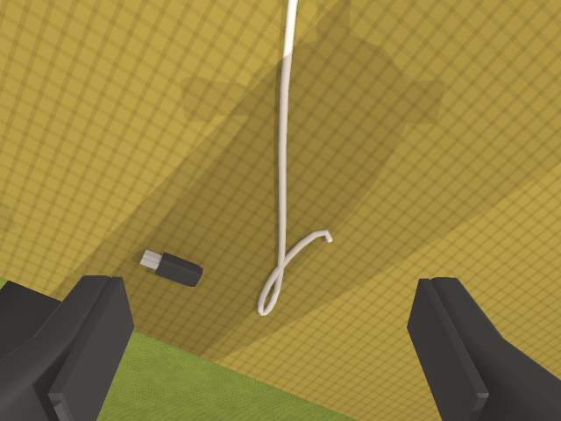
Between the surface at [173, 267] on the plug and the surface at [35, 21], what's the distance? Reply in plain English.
Around 20 centimeters.
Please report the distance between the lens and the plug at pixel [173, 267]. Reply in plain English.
About 33.3 centimeters.
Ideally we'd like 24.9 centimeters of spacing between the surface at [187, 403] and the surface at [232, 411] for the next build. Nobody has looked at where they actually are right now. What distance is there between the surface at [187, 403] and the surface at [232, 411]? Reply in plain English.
Roughly 23.6 centimeters.
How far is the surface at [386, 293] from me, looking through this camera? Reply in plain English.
It's 37.3 centimeters away.
